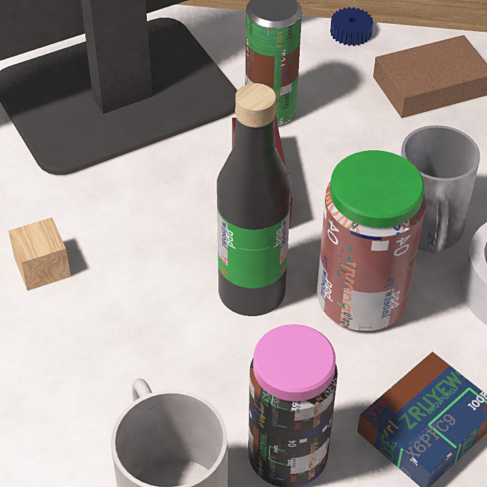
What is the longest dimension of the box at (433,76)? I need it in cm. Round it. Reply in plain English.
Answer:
The span of the box at (433,76) along its longest direction is 11 cm.
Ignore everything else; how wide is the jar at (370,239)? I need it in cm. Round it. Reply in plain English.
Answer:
The jar at (370,239) measures 8 cm across.
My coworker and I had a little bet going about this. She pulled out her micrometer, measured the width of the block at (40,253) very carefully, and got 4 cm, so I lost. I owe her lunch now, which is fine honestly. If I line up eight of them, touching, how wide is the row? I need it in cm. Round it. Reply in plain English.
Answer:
That comes to 32 cm.
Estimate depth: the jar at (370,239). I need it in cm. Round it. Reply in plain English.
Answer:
The jar at (370,239) has a depth from the camera of 83 cm.
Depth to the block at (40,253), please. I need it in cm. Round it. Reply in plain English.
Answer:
The depth at the block at (40,253) is 91 cm.
